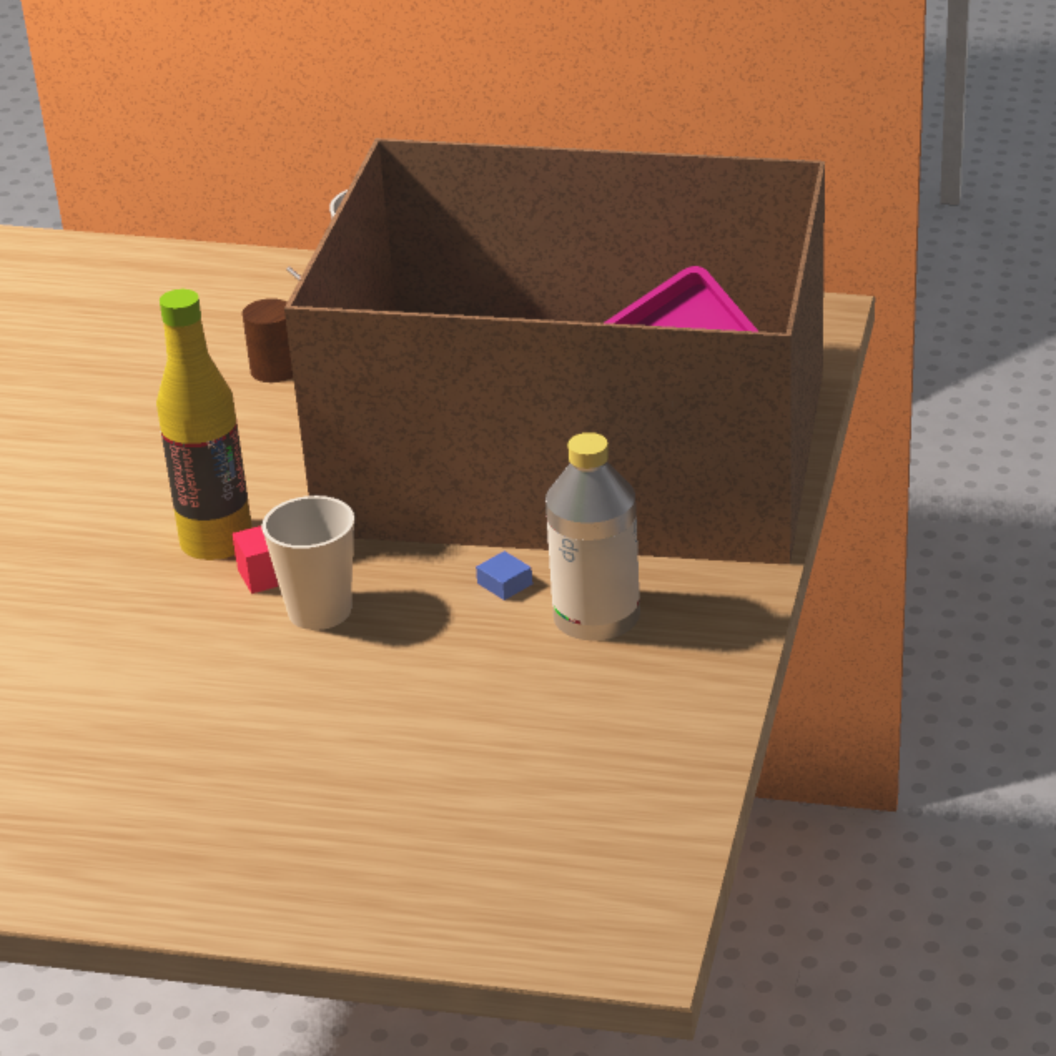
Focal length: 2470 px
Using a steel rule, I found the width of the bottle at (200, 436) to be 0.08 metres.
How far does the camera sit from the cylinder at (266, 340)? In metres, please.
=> The z-distance from the camera to the cylinder at (266, 340) is 3.01 metres.
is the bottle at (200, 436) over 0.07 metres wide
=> yes
